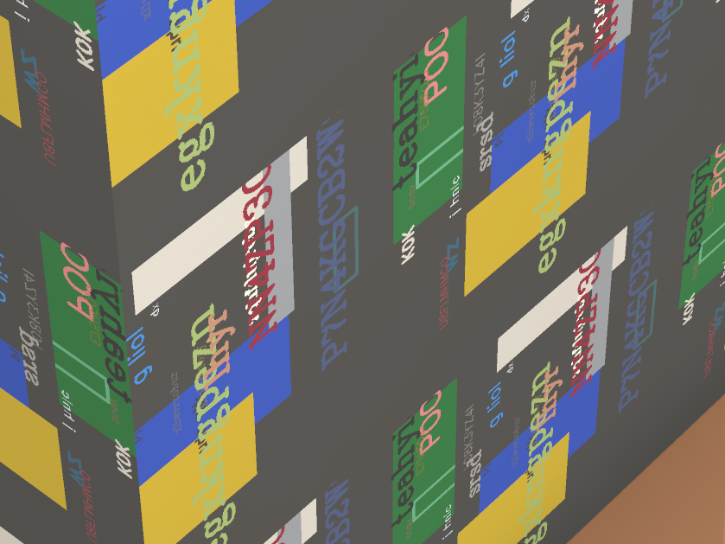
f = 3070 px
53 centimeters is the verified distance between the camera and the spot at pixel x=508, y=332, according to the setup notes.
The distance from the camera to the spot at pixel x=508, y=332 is 53 centimeters.
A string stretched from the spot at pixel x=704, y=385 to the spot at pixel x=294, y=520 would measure 14 centimeters.
